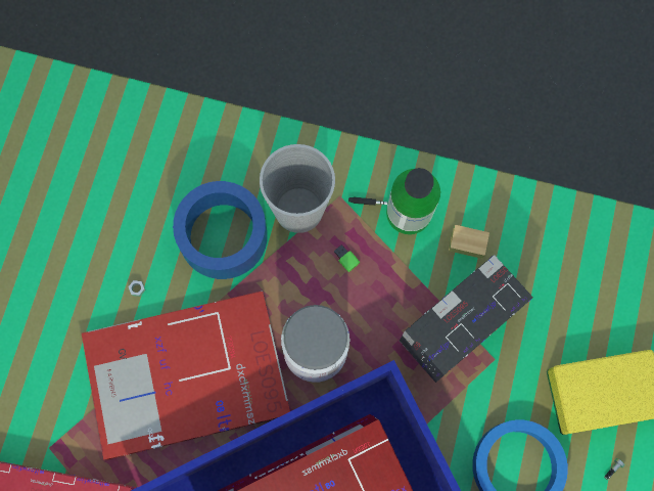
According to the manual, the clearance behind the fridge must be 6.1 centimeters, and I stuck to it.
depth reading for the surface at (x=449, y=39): 206.4 centimeters
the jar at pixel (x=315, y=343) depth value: 94.9 centimeters
